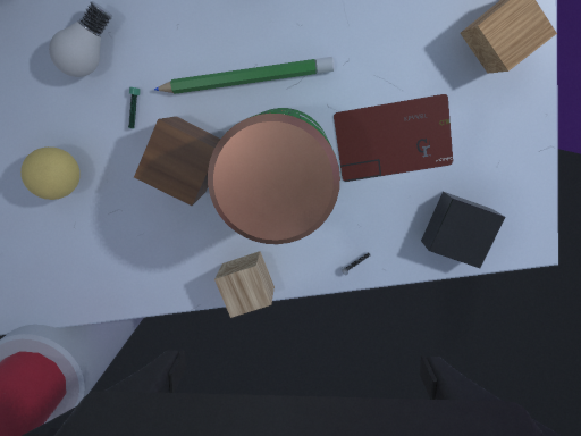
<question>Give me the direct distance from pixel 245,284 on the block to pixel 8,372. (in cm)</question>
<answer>20</answer>
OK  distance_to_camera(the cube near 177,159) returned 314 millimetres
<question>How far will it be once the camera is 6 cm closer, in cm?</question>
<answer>25.4</answer>
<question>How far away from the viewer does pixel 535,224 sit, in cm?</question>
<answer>36.3</answer>
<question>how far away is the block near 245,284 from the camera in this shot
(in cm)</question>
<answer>34.8</answer>
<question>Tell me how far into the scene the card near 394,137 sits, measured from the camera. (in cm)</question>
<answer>34.8</answer>
